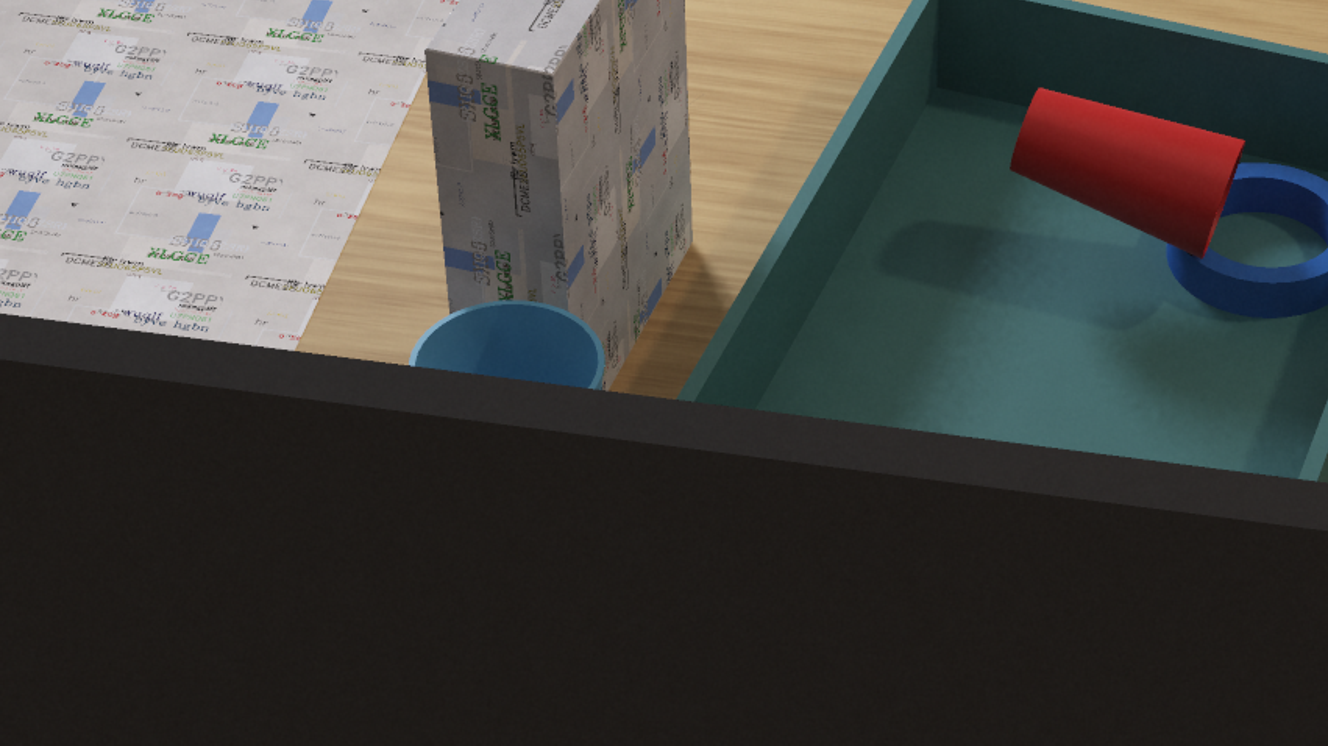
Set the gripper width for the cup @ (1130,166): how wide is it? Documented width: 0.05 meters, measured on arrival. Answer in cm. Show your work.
Actual size ≈ 5.0 cm (your figure)
There's nothing to calculate: the width is 5.0 cm.
